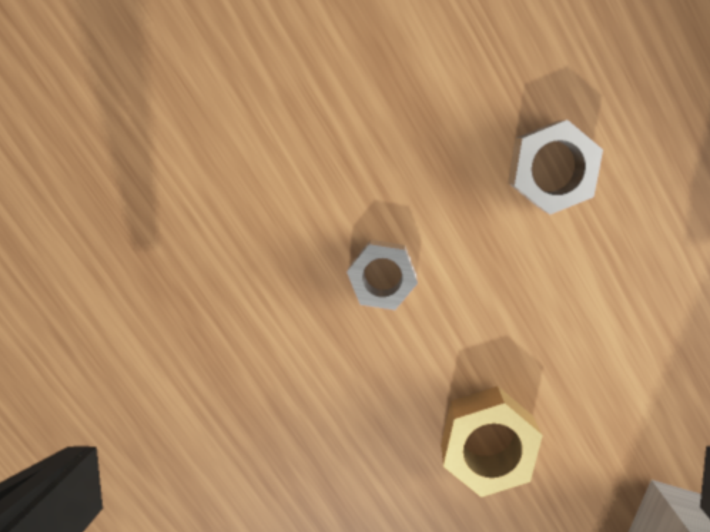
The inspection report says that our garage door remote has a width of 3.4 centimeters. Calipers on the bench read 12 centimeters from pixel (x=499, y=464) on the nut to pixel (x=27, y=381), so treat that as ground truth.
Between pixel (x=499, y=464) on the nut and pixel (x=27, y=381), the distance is 12 centimeters.
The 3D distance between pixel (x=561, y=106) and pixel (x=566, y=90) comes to 0.4 centimeters.
